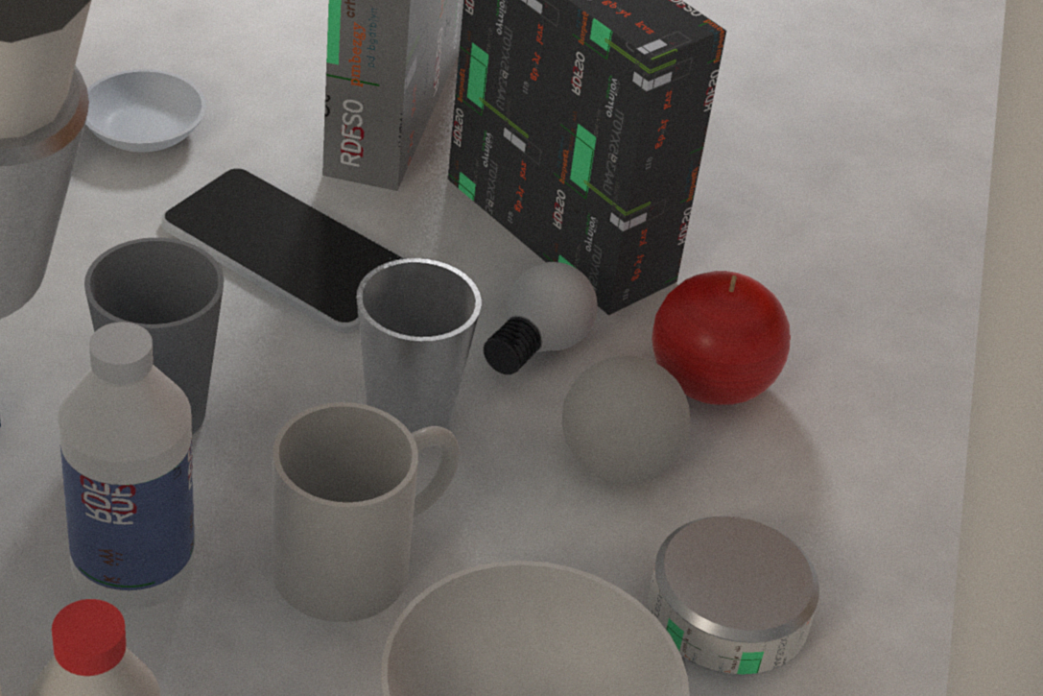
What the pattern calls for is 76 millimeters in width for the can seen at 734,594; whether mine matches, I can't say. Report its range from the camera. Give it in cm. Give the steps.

Physical span ≈ 8.3 cm
Endpoints: (653, 571), (812, 620)
Span in the image = √((812 − 653)² + (620 − 571)²) = 166 px
Focal length ≈ 1940 px
Depth = focal length × physical span / span in the image = 1940 × 8.3 / 166 = 97.0 cm
